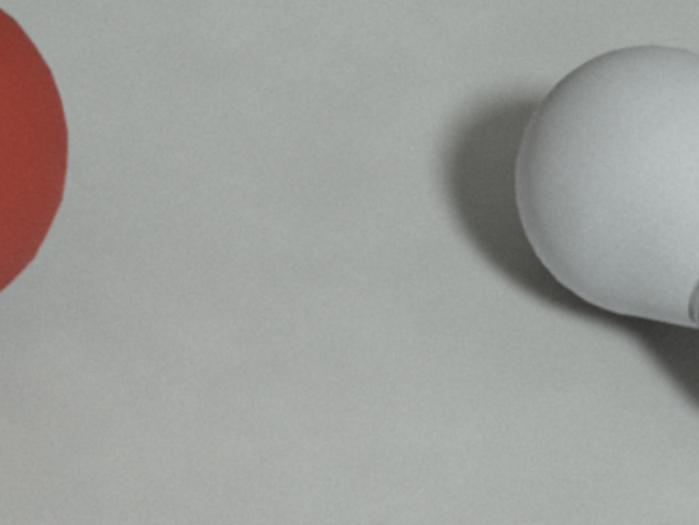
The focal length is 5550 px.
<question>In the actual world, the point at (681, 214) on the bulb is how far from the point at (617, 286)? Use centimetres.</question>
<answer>Taking depth into account, the point at (681, 214) on the bulb and the point at (617, 286) are 2.2 centimeters apart.</answer>
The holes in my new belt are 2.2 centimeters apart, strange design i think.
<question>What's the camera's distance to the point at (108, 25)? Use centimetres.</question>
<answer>The point at (108, 25) sits 121.1 centimeters from the camera.</answer>
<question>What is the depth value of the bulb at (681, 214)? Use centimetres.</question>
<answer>The scene depth at the bulb at (681, 214) is 112.6 centimeters.</answer>
